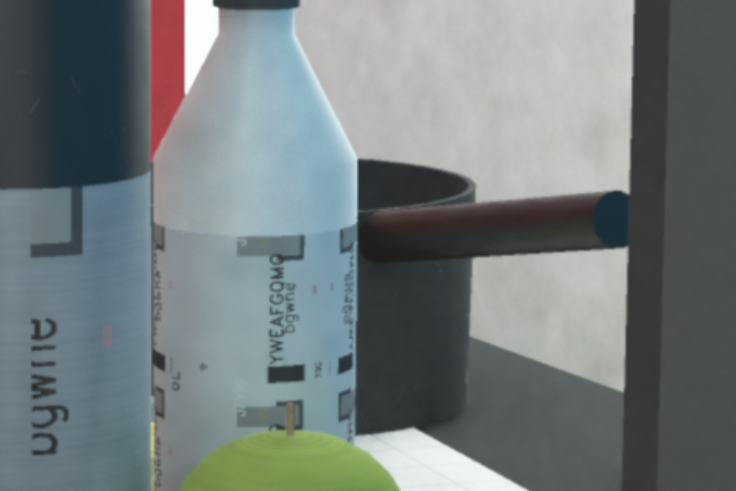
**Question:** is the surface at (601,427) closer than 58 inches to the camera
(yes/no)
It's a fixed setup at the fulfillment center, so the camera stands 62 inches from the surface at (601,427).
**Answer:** no

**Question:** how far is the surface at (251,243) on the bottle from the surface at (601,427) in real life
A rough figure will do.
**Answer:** ~16 inches

